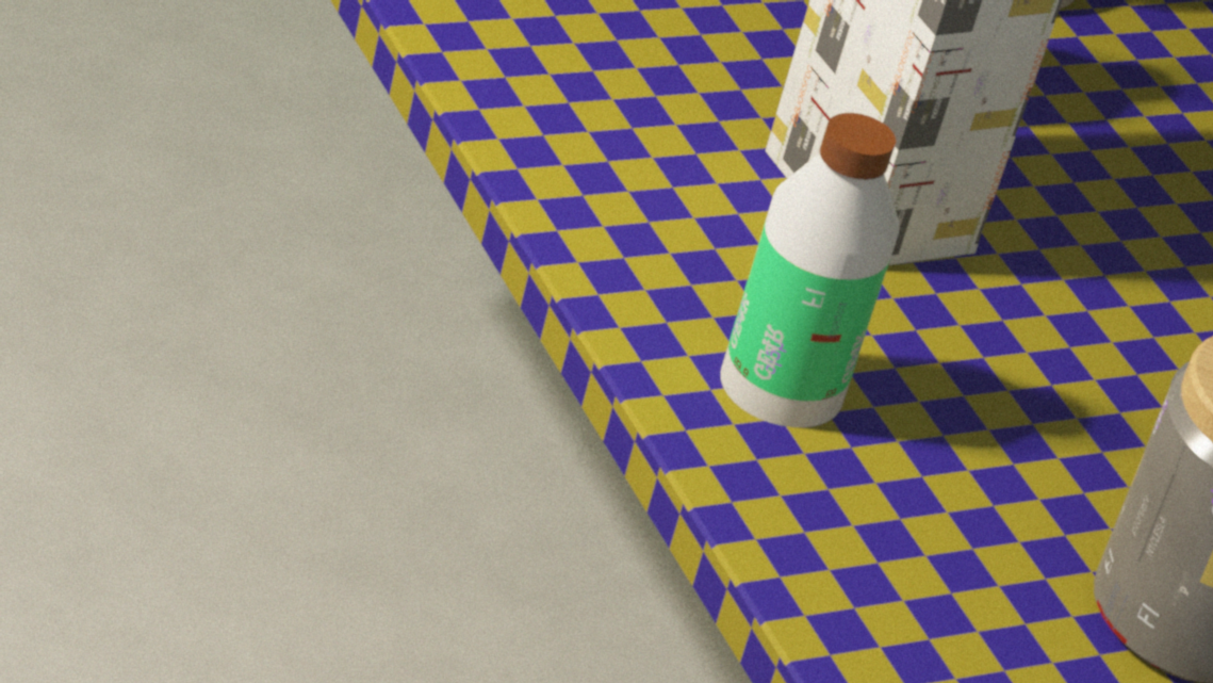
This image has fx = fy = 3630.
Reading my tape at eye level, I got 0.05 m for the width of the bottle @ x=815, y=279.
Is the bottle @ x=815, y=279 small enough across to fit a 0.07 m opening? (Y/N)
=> Y
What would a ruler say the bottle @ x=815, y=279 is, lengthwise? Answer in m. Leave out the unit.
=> 0.13
